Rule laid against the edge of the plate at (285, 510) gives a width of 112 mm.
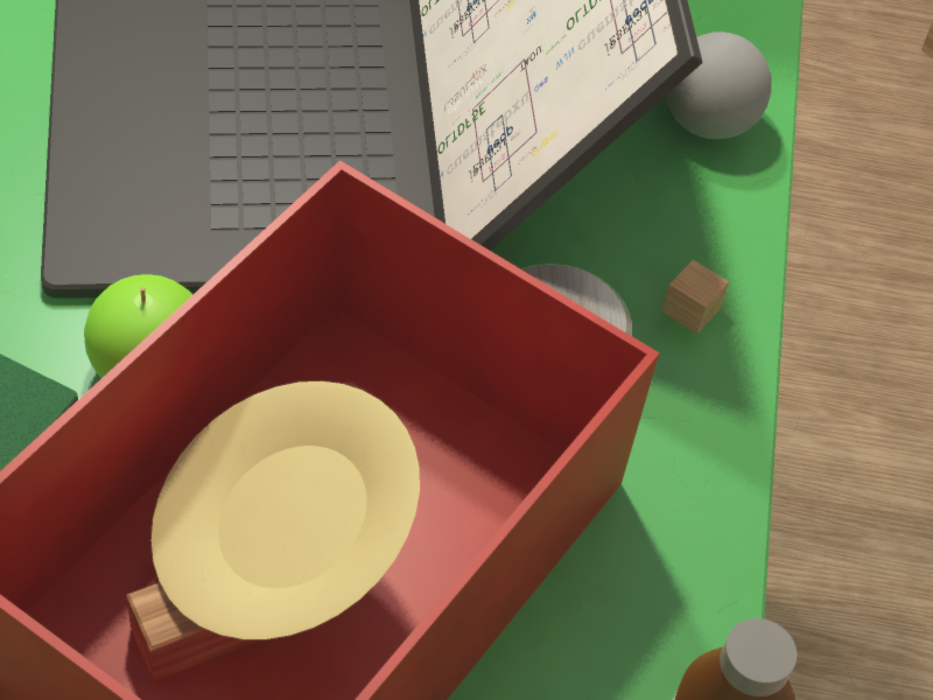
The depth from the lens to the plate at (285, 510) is 708 mm.
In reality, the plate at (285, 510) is 112 mm wide.
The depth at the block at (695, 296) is 827 mm.
